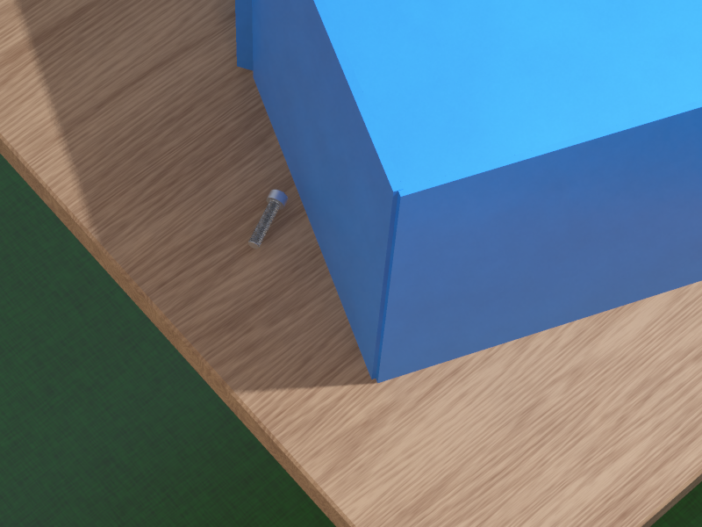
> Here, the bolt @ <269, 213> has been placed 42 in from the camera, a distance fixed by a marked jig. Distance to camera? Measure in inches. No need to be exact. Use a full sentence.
Relative to the camera, the bolt @ <269, 213> sits at a depth of 42 in.
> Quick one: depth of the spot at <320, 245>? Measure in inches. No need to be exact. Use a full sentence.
Measured from the camera, the spot at <320, 245> is 42 in away.
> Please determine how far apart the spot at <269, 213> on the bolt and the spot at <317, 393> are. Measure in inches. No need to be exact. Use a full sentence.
Going straight from the spot at <269, 213> on the bolt to the spot at <317, 393> covers 4 in.
